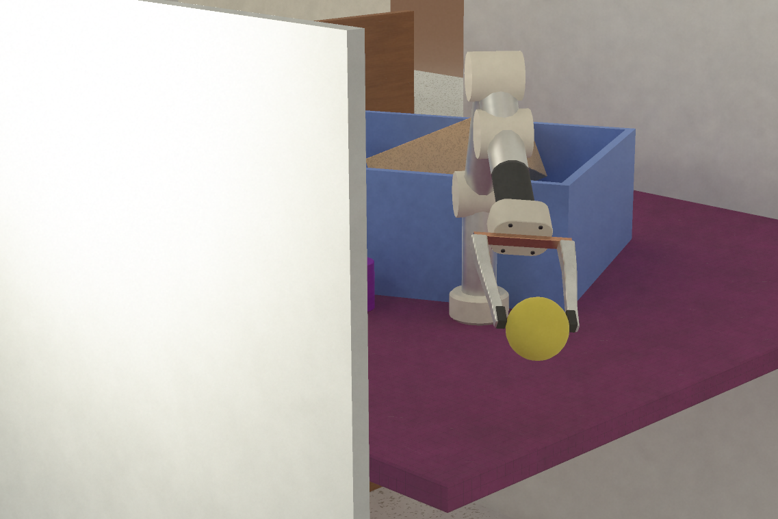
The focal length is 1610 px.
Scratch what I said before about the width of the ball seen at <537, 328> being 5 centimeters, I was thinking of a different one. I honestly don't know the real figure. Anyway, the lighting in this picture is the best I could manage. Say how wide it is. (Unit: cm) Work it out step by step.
Distance from the camera ≈ 165.6 cm
Opposite edges: (506, 328), (568, 328)
Size in the image = 568 - 506 = 62 px
Actual size = distance from the camera · size in the image / focal length = 165.6 · 62 / 1610 = 6.4 cm
